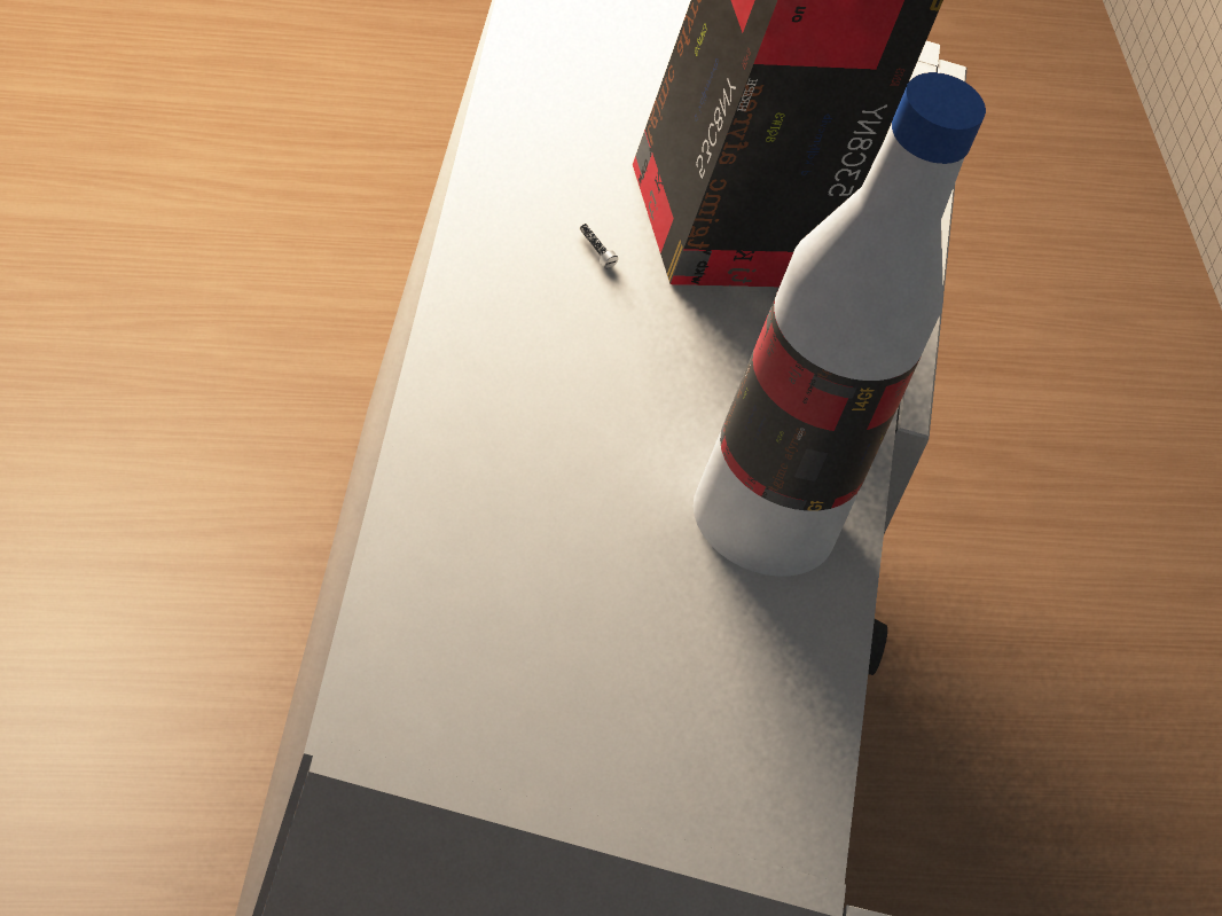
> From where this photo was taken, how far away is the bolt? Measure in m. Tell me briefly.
1.55 metres.
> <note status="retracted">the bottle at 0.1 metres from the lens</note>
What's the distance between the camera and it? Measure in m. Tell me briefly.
Depth: 1.36 metres.
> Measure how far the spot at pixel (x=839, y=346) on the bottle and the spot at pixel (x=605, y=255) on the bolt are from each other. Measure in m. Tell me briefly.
Roughly 0.21 metres.
